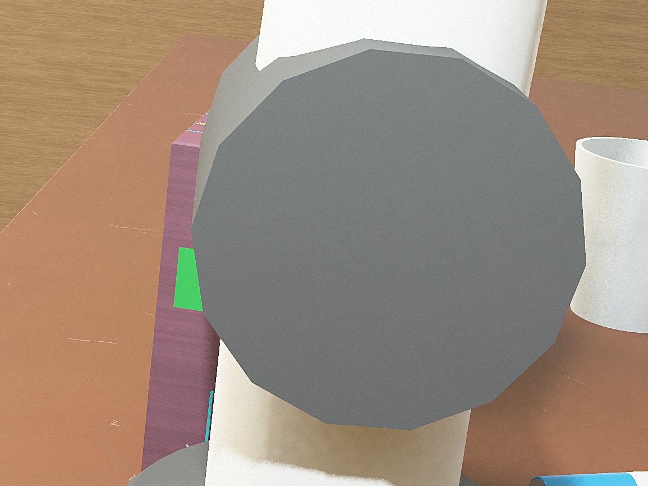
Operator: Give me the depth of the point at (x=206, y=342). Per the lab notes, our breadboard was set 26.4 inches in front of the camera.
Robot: 19.9 inches
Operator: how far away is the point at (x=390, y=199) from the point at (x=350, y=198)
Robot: 0.4 inches
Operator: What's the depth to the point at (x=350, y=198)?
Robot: 13.8 inches
